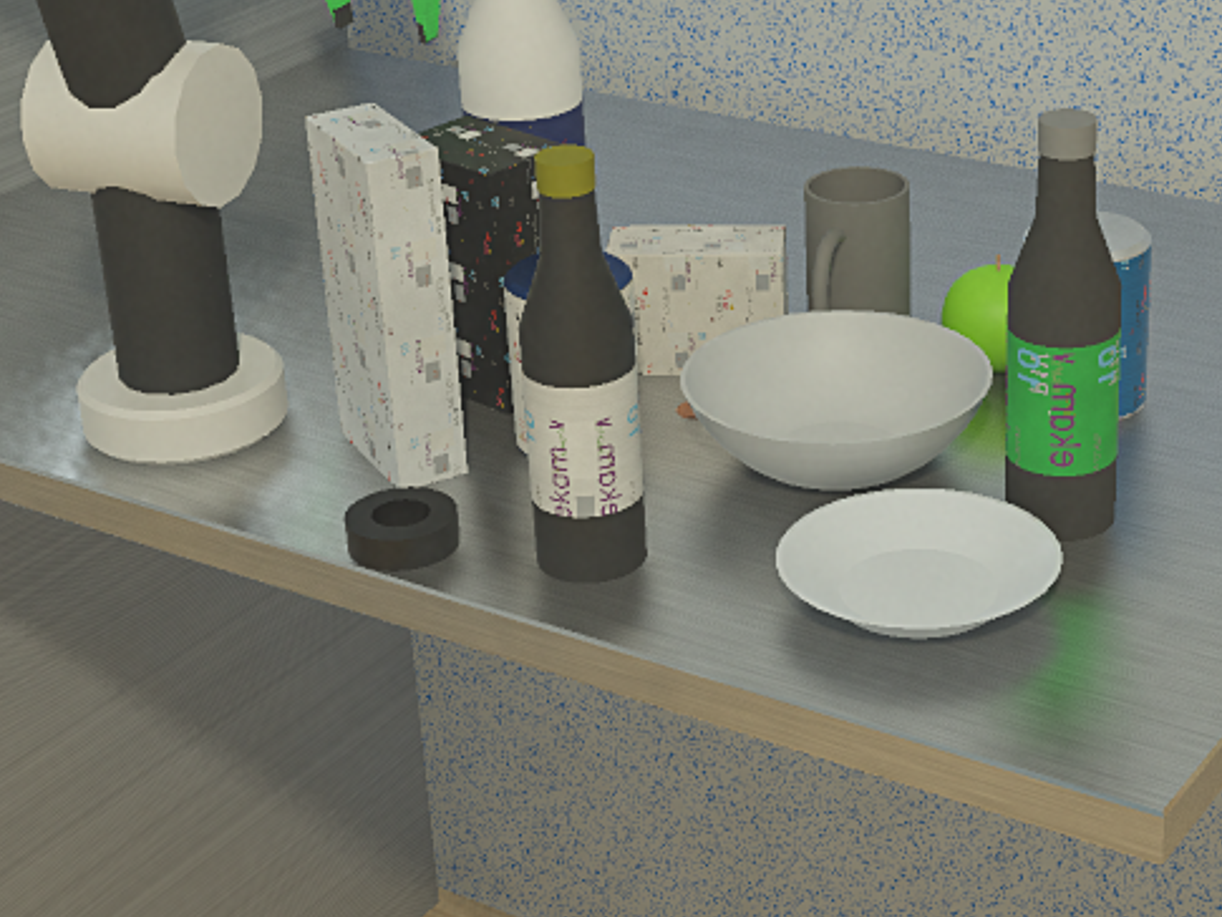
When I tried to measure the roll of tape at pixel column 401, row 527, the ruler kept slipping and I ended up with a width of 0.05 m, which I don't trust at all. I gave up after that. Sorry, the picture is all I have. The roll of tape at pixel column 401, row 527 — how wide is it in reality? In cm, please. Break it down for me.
Depth ≈ 141.1 cm
Opposite edges: (346, 529), (457, 529)
Size in the image = 457 - 346 = 111 px
Focal length ≈ 2610 px
Real size = depth * size in the image / focal length = 141.1 * 111 / 2610 = 6.0 cm
